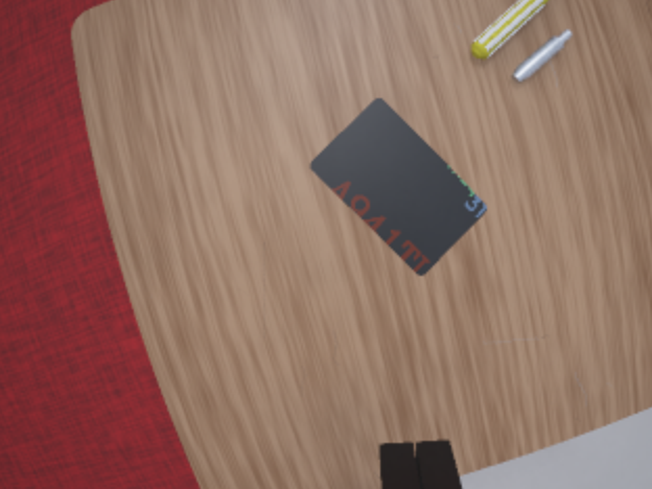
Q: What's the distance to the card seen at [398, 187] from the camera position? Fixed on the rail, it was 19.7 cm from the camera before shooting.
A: 19.7 cm.
